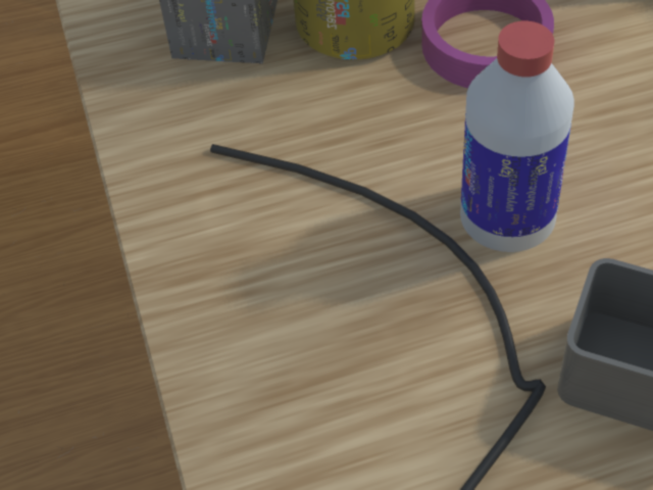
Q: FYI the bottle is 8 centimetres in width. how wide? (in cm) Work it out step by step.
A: Actual size ≈ 8.0 cm (from the question)
There's nothing to calculate: the width is 8.0 cm.
